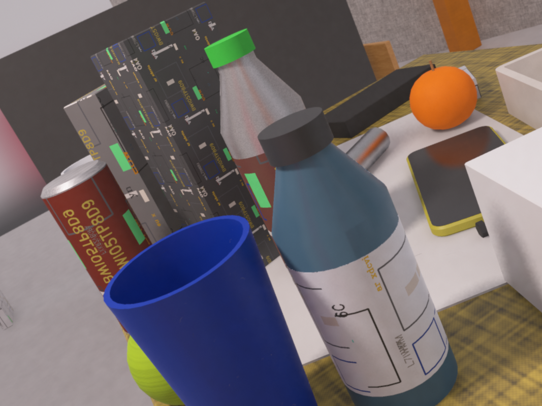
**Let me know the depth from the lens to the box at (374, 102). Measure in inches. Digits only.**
27.7

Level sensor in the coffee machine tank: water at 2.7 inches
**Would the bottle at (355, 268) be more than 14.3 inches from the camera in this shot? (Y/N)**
N

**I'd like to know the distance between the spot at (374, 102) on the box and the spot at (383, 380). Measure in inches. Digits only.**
19

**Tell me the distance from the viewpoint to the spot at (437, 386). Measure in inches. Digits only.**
10.8

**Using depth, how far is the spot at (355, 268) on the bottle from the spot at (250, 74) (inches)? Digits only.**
6.7

